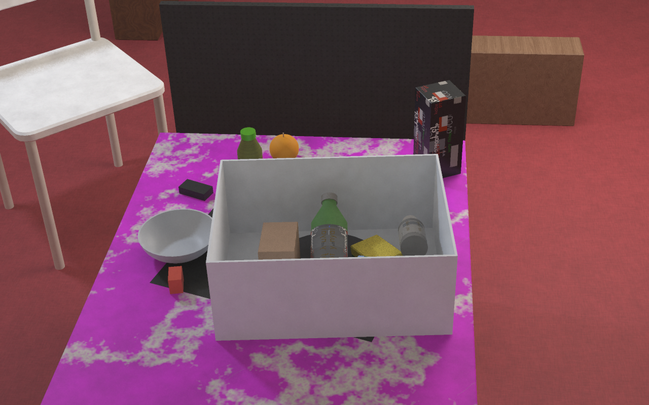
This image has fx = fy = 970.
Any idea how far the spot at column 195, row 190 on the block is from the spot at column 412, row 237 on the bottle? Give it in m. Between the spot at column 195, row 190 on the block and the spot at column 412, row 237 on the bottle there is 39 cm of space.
0.39 metres
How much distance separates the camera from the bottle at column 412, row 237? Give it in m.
1.28 metres
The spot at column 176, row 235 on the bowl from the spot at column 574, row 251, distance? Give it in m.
1.03 metres
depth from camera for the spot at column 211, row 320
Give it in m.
1.28 metres
